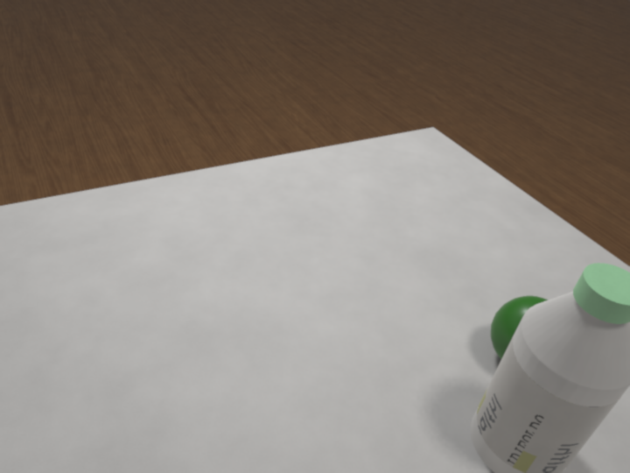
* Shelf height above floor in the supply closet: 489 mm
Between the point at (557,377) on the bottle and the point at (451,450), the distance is 103 mm.
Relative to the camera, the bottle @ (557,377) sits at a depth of 268 mm.
